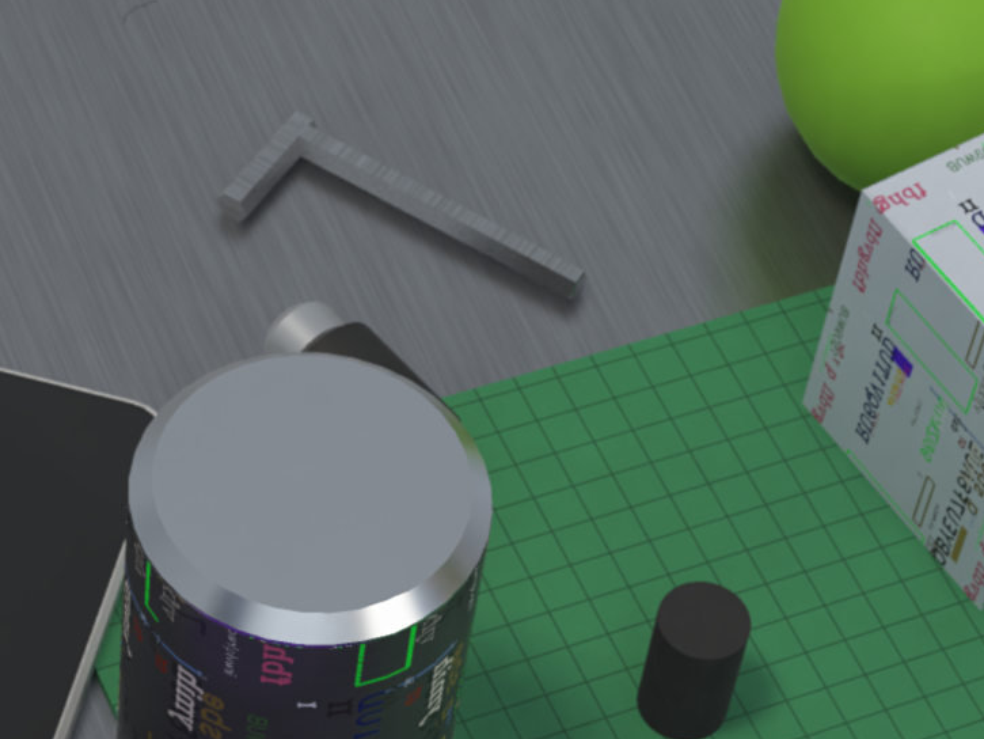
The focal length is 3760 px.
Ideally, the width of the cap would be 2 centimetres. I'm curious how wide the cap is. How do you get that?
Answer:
Distance from the camera ≈ 78.4 cm
Opposite edges: (649, 649), (737, 674)
Span in pixels = √((737 − 649)² + (674 − 649)²) = 91 px
Physical span = distance from the camera × span in pixels / focal length = 78.4 × 91 / 3760 = 1.9 cm
